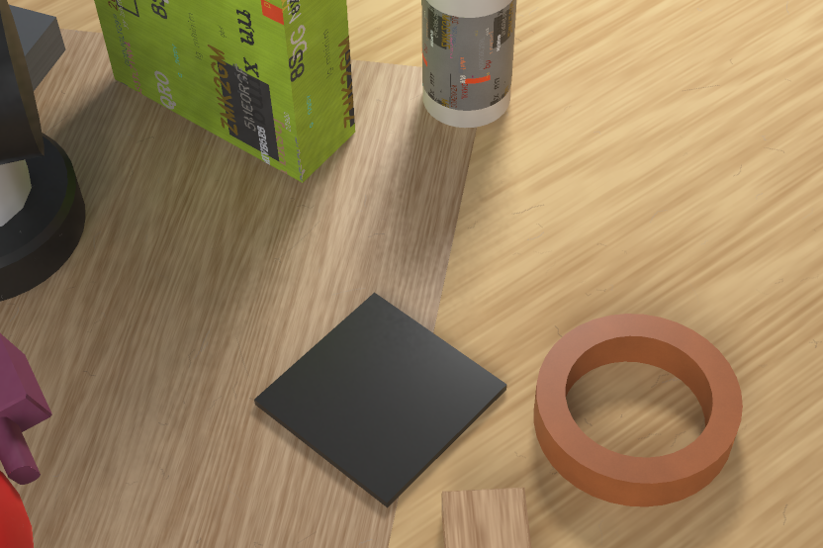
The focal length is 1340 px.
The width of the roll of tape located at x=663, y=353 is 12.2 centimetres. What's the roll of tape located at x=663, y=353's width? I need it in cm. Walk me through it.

Actual size ≈ 12.2 cm (from the question)
Answer: 12.2 cm
